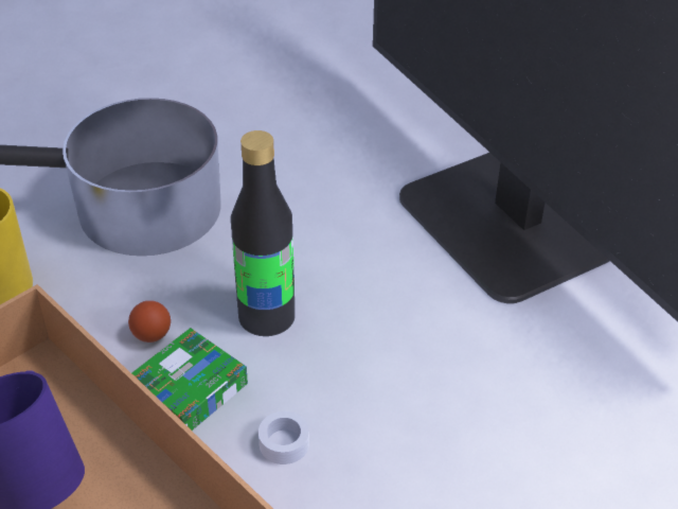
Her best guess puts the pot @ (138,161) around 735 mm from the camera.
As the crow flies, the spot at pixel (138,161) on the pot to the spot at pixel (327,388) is 417 mm.
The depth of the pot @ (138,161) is 1318 mm.
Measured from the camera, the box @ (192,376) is 1046 mm away.
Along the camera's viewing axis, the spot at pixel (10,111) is 1403 mm out.
